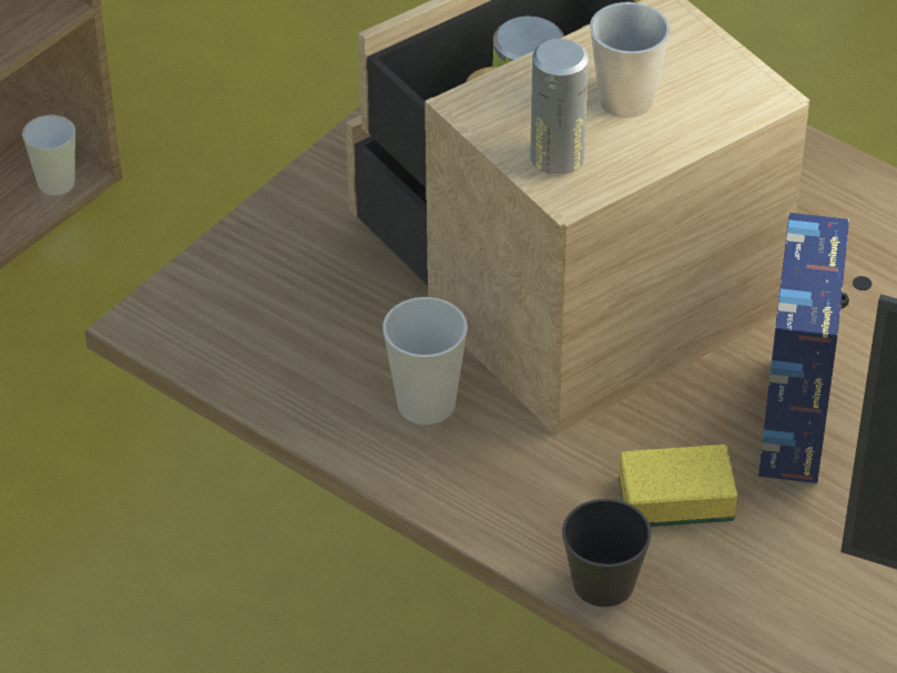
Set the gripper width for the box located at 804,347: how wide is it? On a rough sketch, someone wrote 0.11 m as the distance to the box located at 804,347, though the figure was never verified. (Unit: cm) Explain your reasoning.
Depth ≈ 271.0 cm
Endpoints: (773, 344), (834, 351)
Size in the image = √((834 − 773)² + (351 − 344)²) = 61 px
Focal length ≈ 2800 px
Real size = depth × size in the image / focal length = 271.0 × 61 / 2800 = 5.9 cm
